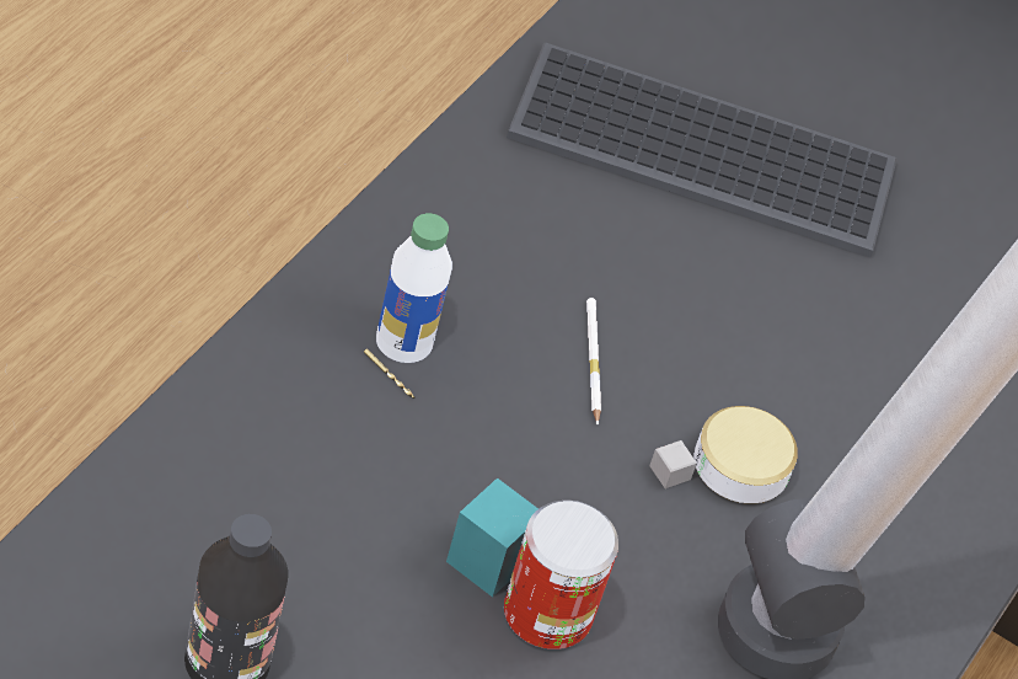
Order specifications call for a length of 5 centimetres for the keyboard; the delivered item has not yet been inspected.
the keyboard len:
36 centimetres.
